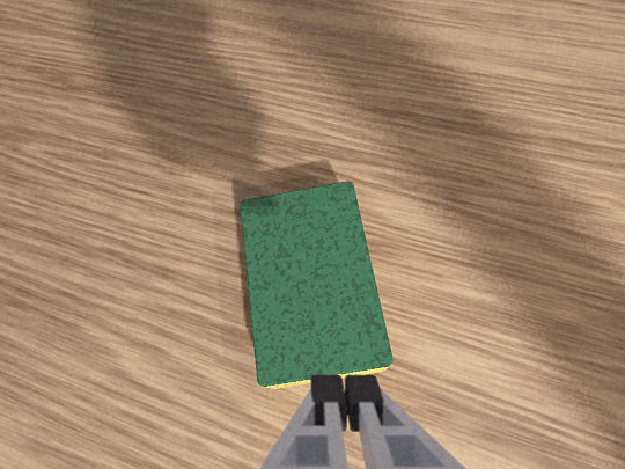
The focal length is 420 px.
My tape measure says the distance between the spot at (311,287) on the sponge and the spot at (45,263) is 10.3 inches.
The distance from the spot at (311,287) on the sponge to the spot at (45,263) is 10.3 inches.
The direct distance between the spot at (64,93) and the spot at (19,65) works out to 3.3 inches.
